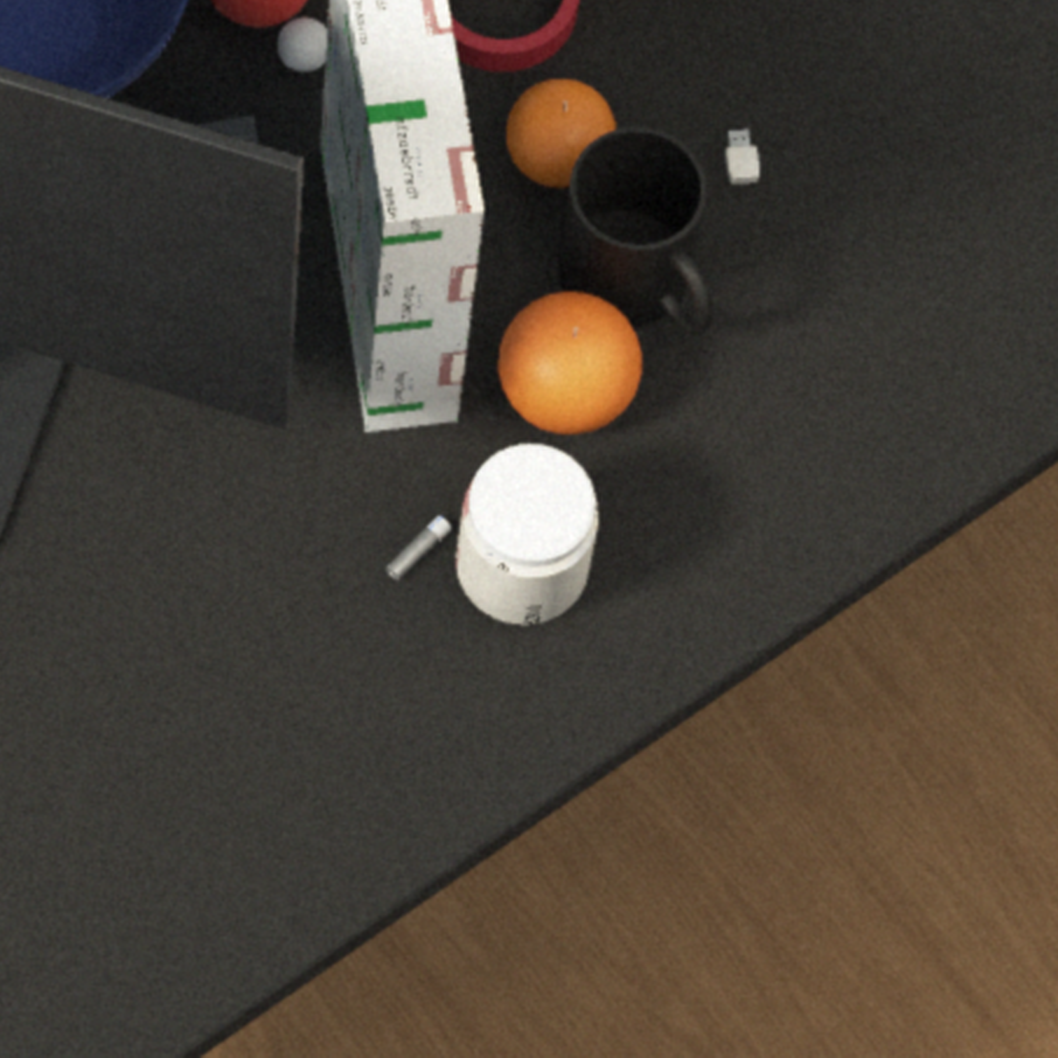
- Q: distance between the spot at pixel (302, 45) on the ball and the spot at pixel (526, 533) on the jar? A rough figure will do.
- 37 cm
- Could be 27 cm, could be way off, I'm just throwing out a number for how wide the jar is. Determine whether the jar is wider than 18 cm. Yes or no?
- no
